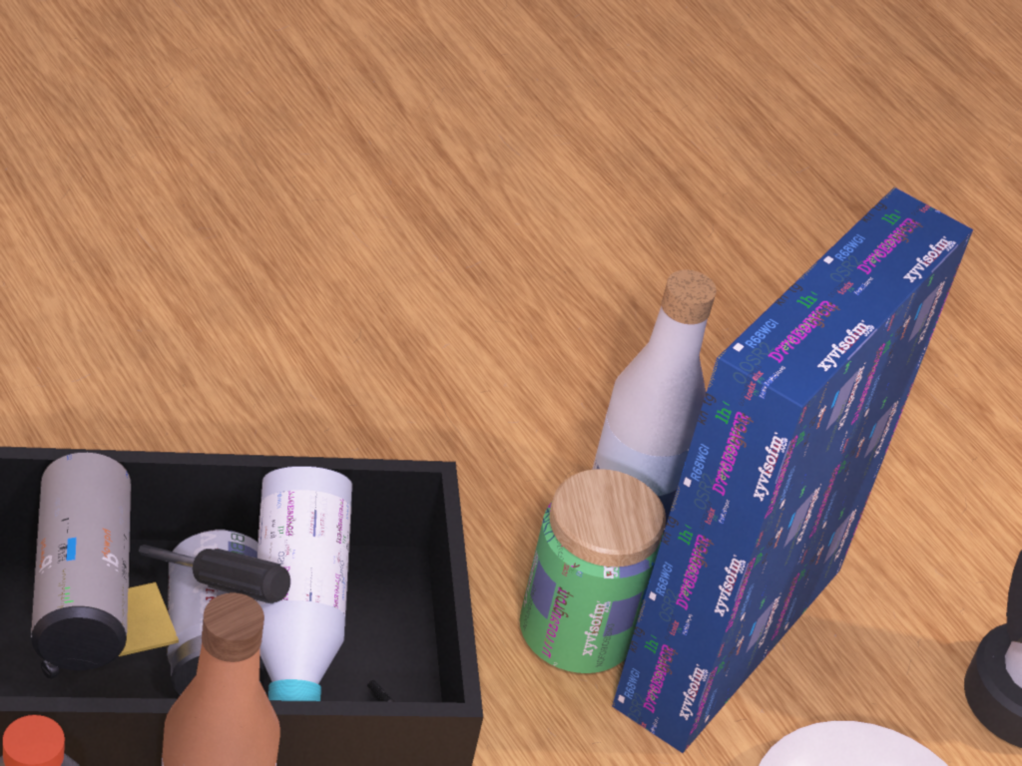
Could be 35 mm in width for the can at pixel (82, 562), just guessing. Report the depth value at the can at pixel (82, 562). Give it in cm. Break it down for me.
True size ≈ 5.2 cm
Endpoints: (36, 558), (127, 563)
Size in pixels = √((127 − 36)² + (563 − 558)²) = 91 px
Focal length ≈ 2210 px
Distance from the camera = focal length × true size / size in pixels = 2210 × 5.2 / 91 = 126.3 cm
